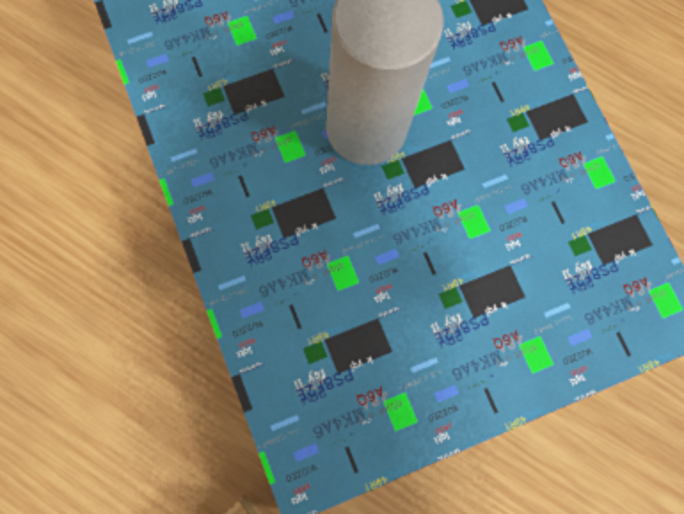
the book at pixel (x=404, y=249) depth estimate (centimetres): 25.3
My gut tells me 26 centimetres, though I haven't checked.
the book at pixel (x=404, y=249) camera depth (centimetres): 25.3
